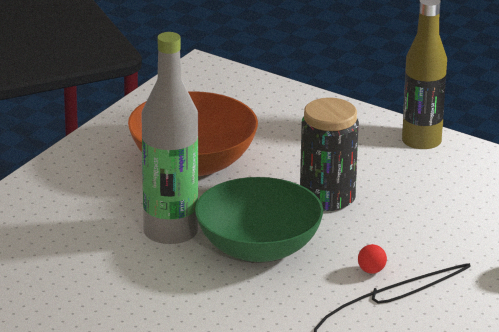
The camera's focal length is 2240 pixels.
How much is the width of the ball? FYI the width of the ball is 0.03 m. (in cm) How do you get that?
True size = 3.0 cm (from the question)
No estimate is needed, so the answer is 3.0 cm.
